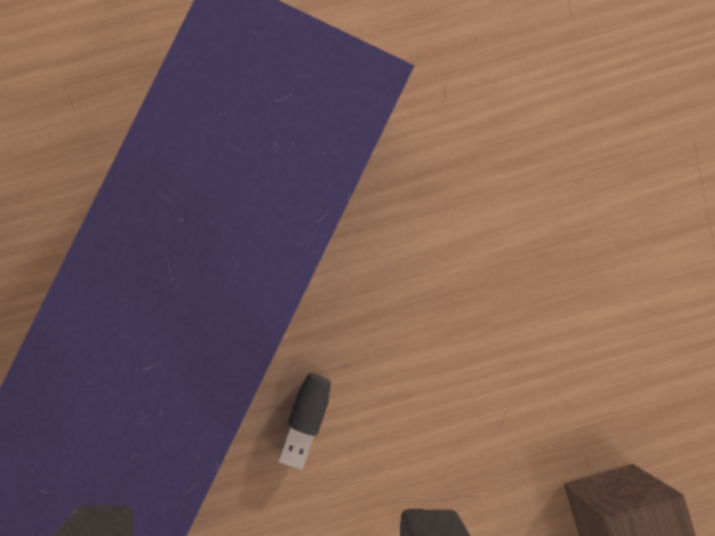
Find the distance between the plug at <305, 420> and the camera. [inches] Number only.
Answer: 7.4
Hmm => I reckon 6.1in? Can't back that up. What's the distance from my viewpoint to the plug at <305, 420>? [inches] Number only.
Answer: 7.4
